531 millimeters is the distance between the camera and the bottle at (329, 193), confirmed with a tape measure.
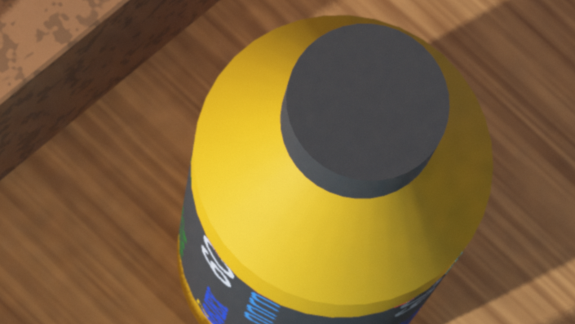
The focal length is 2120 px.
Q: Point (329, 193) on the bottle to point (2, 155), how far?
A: 153 millimeters.
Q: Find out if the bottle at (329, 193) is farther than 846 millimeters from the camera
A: No.
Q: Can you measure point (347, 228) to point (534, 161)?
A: 167 millimeters.
